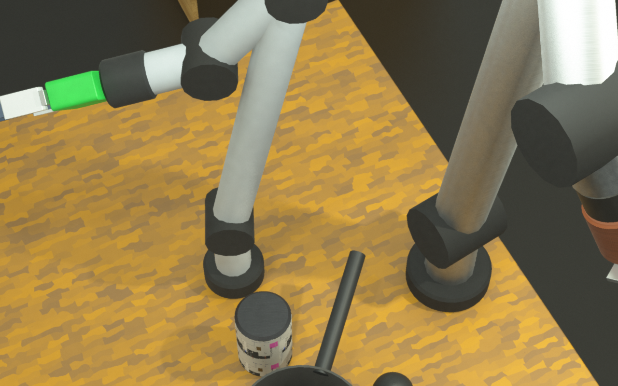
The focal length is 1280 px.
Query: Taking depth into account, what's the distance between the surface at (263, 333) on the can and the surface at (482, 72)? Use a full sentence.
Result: Measured point to point, the surface at (263, 333) on the can and the surface at (482, 72) are 47.2cm apart.
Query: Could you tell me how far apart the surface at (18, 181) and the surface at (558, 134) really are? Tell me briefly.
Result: The surface at (18, 181) and the surface at (558, 134) are 102.5cm apart.
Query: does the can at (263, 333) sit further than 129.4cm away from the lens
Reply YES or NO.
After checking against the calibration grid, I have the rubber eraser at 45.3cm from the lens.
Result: YES.
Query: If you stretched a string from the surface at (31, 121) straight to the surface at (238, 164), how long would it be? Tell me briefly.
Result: Straight-line distance, the surface at (31, 121) to the surface at (238, 164): 54cm.
